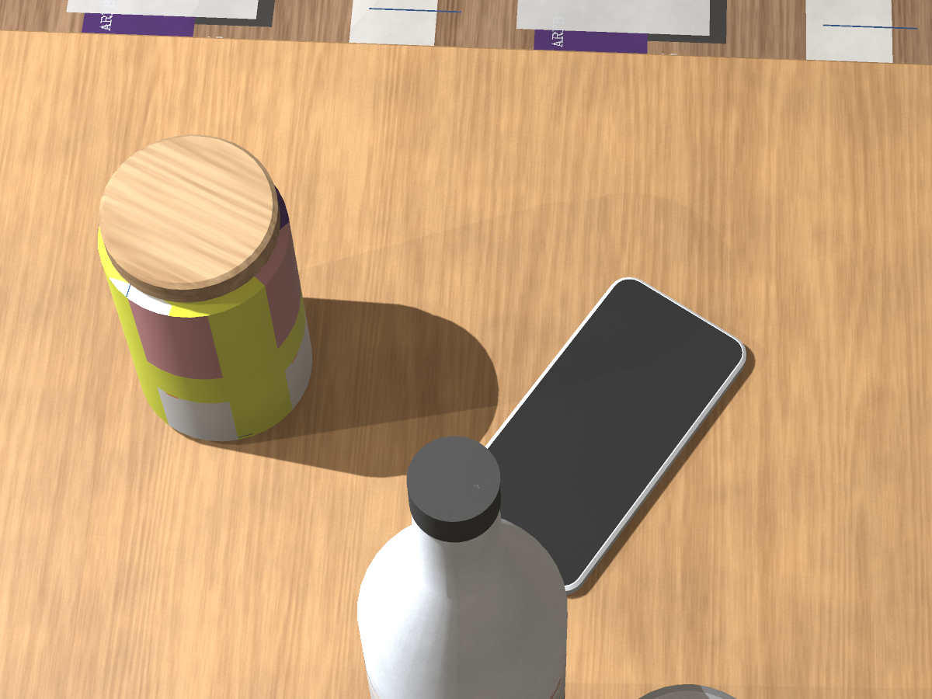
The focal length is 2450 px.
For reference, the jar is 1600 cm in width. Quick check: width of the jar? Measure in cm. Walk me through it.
1600 cm can't be right, so I'll go by the picture.
Distance from the camera: about 103.7 cm
Edge pixels: (117, 310), (297, 265)
Size in pixels = sqrt((297 - 117)^2 + (310 - 265)^2) = 186 px
True size = distance from the camera * size in pixels / focal length = 103.7 * 186 / 2450 = 7.9 cm
